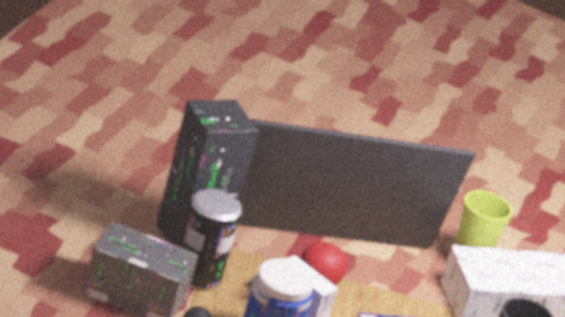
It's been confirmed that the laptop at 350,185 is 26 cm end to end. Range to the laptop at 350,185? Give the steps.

Real span ~ 26.0 cm (from the question)
Endpoints: (246, 172), (453, 201)
Span in the image = sqrt((453 - 246)**2 + (201 - 172)**2) = 209 px
Focal length ~ 2080 px
Depth = focal length * real span / span in the image = 2080 * 26.0 / 209 = 258.8 cm
